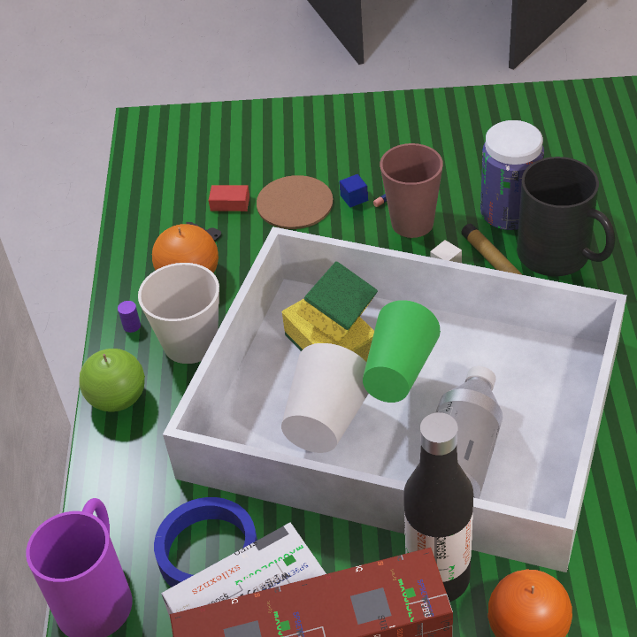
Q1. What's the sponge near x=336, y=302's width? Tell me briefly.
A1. The sponge near x=336, y=302 has a width of 0.058m.

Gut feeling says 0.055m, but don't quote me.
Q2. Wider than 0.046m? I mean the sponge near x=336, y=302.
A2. Yes

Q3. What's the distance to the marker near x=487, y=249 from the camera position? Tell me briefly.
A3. The scene depth at the marker near x=487, y=249 is 1.386m.

